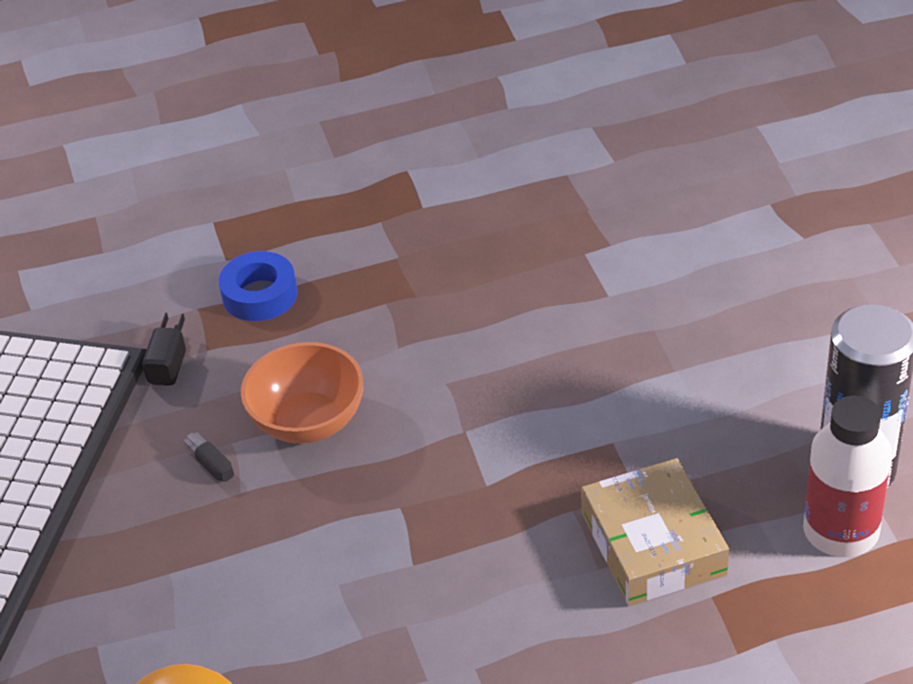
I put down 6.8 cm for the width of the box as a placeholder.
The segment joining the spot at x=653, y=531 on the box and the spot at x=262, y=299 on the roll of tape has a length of 36.6 cm.
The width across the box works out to 7.4 cm.
